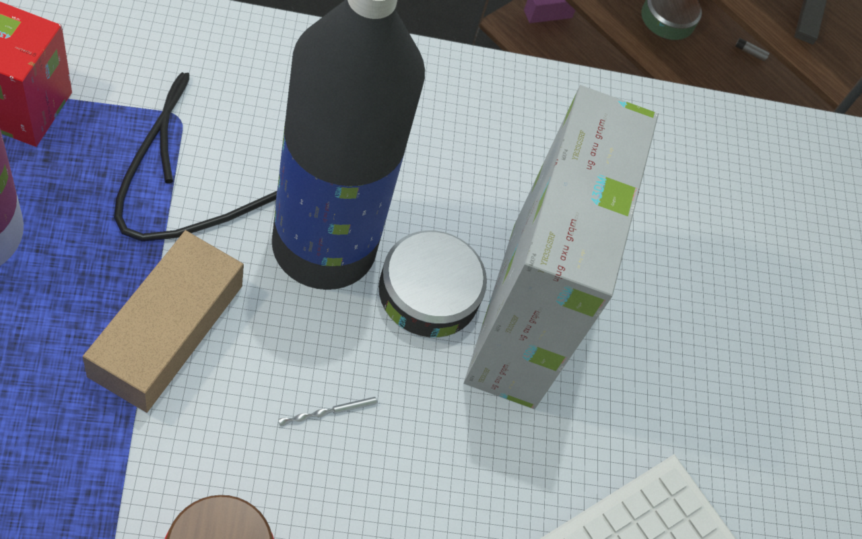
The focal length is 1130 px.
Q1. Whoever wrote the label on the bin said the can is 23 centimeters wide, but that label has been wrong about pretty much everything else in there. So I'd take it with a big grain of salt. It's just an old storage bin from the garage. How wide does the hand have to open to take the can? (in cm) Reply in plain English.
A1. In reality, the can is 8.3 centimeters wide.

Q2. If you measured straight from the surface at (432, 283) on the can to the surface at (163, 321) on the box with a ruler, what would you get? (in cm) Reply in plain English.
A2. The distance from the surface at (432, 283) on the can to the surface at (163, 321) on the box is 21 centimeters.

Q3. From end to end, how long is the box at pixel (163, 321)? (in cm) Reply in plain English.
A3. The overall length of the box at pixel (163, 321) works out to 13.3 centimeters.

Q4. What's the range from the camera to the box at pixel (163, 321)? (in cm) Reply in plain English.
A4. The box at pixel (163, 321) is at a depth of 83.4 centimeters.

